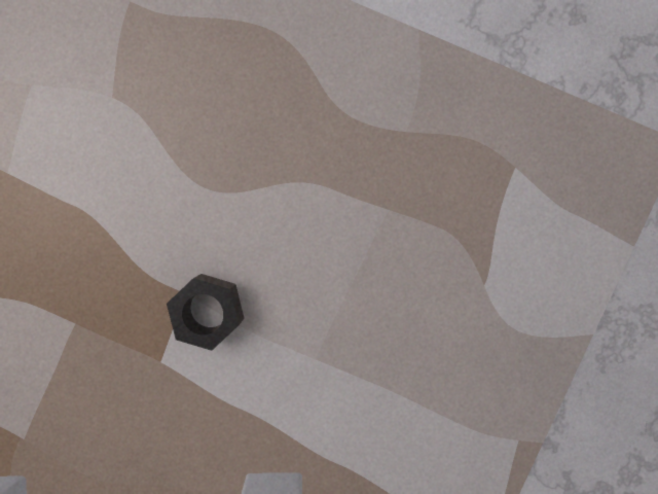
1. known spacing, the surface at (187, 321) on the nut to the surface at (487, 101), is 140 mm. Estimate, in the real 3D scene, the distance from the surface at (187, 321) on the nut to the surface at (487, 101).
The answer is 140 mm.
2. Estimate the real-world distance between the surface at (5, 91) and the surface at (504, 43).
I get 189 mm.
